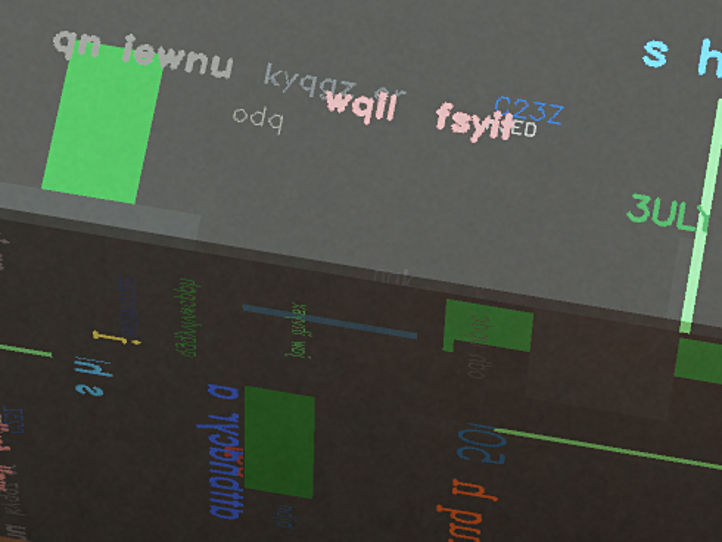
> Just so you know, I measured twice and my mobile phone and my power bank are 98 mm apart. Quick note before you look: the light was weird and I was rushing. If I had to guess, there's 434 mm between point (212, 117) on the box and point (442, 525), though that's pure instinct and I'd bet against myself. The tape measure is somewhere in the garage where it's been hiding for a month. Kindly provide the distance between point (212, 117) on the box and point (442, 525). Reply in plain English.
It comes to 65 mm.
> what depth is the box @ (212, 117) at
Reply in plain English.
It's 600 mm away.
